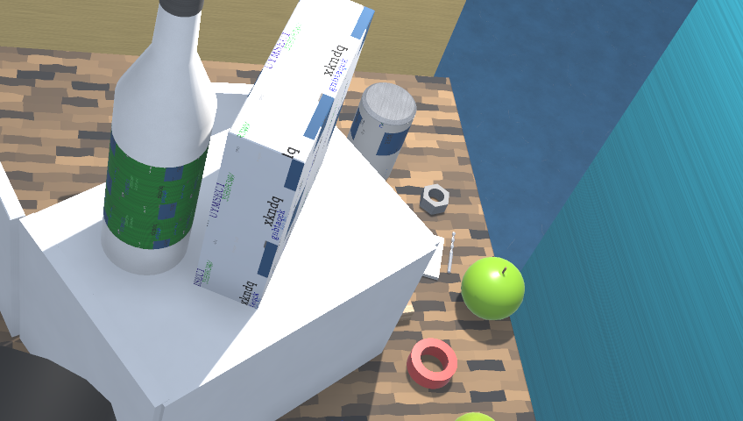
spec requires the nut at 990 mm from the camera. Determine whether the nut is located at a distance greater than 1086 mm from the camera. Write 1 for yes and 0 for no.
1
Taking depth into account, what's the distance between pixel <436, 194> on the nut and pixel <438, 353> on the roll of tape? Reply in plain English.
Estimated: 228 mm.
